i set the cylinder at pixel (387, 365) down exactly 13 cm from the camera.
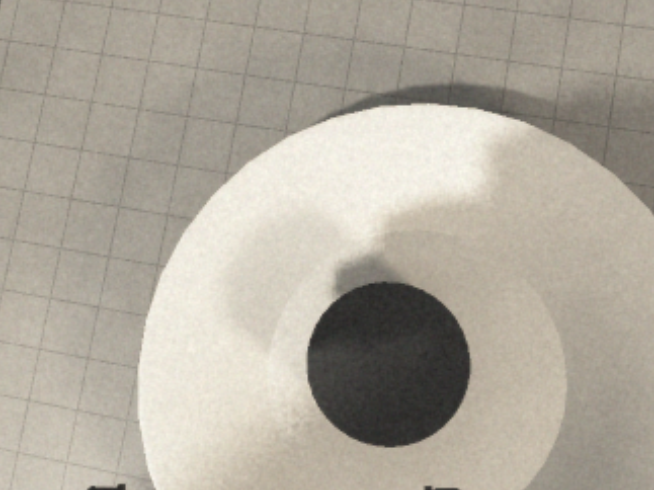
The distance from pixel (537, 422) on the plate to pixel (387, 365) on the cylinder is 5 cm.
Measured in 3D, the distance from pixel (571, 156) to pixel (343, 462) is 10 cm.
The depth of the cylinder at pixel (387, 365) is 13 cm.
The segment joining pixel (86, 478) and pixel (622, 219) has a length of 15 cm.
